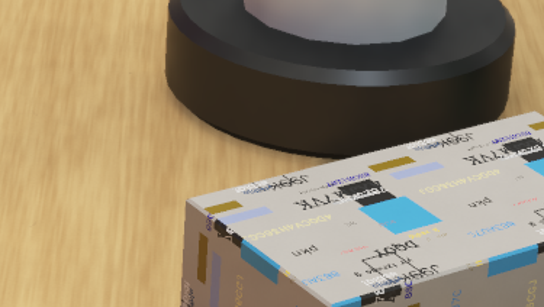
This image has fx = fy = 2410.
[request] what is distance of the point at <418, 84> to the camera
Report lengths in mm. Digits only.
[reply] 846
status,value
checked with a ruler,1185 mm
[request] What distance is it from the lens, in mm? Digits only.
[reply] 1185
